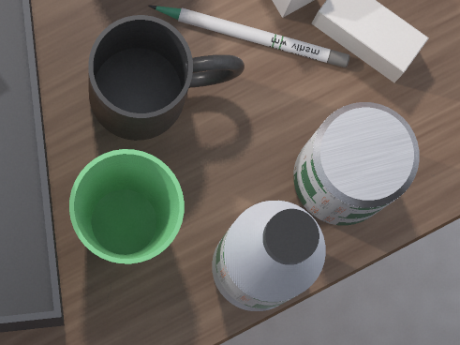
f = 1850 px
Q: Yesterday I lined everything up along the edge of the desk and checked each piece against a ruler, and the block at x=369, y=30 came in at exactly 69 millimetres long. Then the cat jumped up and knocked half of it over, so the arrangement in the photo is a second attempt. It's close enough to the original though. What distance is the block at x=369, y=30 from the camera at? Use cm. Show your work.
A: True size = 6.9 cm (your figure)
Opposite edges: (327, 0), (411, 60)
Size in pixels = √((411 - 327)² + (60 - 0)²) = 103 px
Distance from the camera = focal length × true size / size in pixels = 1850 × 6.9 / 103 = 123.9 cm
